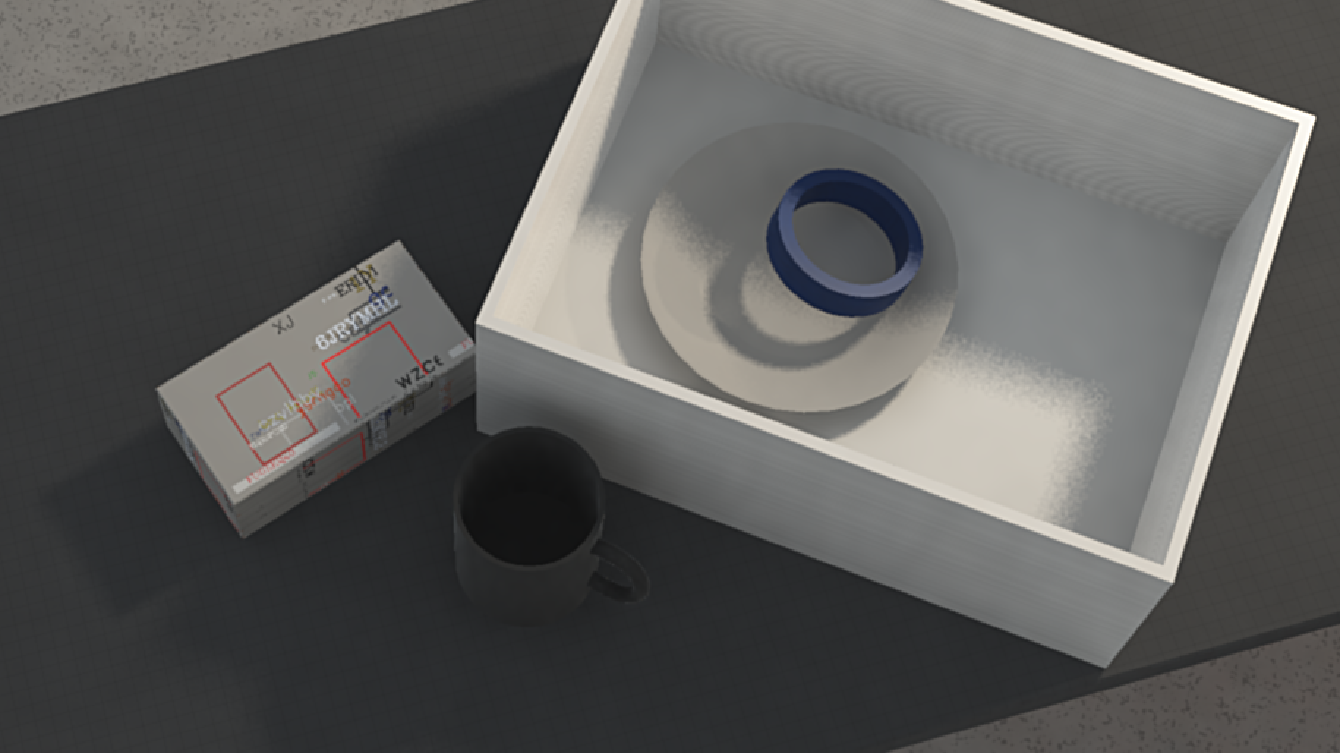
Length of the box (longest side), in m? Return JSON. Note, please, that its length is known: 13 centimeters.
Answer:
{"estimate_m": 0.13}
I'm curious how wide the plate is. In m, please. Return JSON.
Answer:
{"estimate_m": 0.14}
